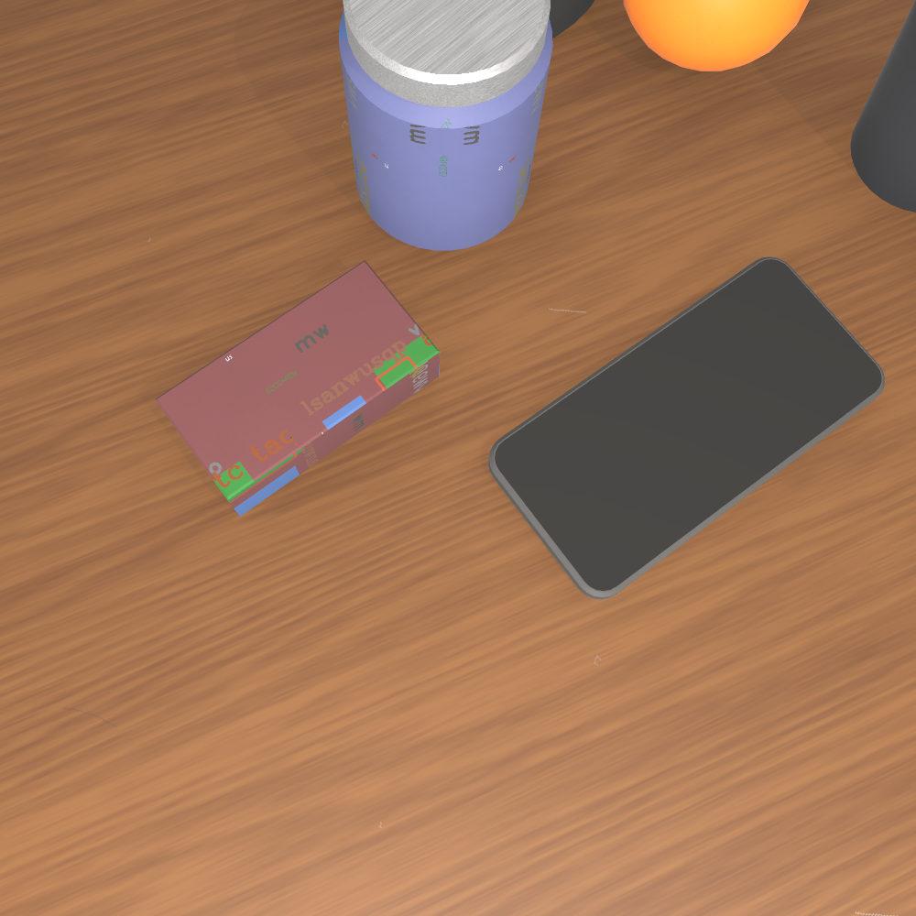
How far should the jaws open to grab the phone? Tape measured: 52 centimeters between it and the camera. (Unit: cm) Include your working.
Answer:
Distance from the camera ~ 52.0 cm (given)
Endpoints: (630, 347), (743, 497)
Span in pixels = sqrt((743 - 630)**2 + (497 - 347)**2) = 188 px
Focal length ~ 1000 px
Physical span = distance from the camera * span in pixels / focal length = 52.0 * 188 / 1000 = 9.8 cm
